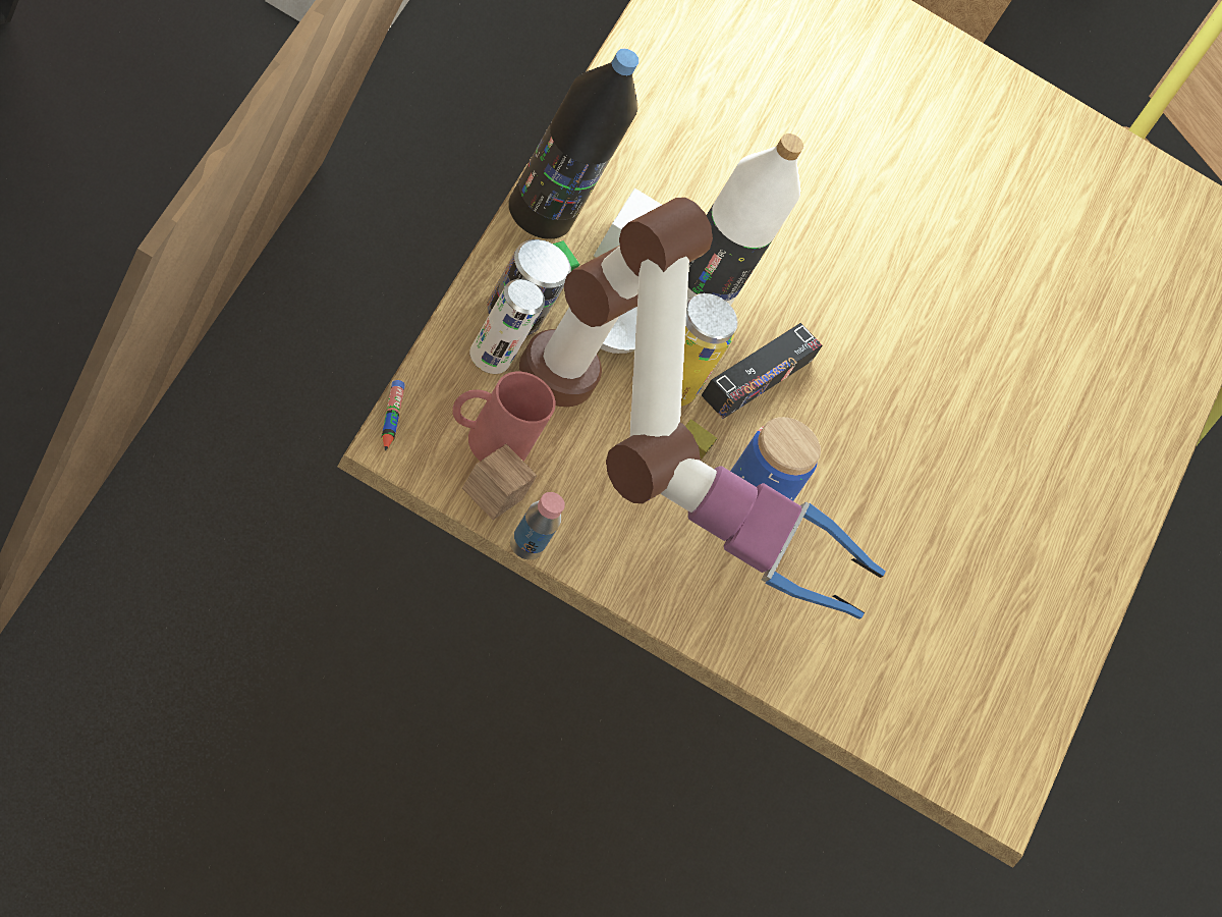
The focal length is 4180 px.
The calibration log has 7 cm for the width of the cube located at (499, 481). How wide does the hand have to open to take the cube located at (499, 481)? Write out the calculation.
Real size ≈ 7.0 cm (as stated)
So the width is 7.0 cm.
